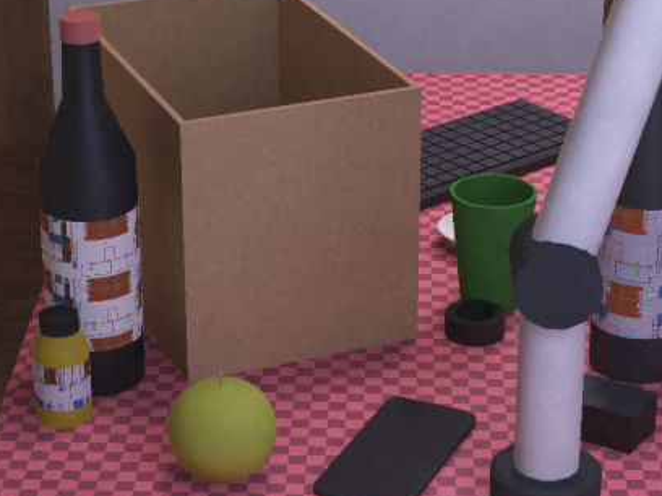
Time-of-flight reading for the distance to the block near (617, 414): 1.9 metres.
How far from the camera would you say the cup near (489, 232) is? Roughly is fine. 2.1 metres
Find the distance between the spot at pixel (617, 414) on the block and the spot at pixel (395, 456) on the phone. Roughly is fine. 0.2 metres
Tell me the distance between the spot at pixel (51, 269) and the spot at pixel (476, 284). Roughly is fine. 0.4 metres
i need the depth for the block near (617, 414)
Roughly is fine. 1.9 metres
